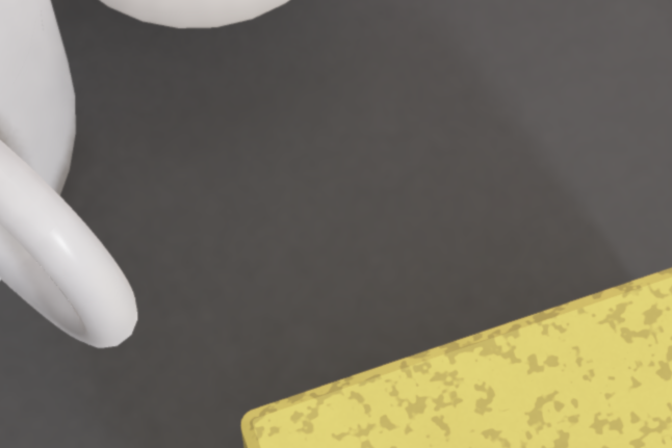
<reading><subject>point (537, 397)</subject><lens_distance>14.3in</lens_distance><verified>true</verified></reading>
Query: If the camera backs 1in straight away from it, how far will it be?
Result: 15.3in
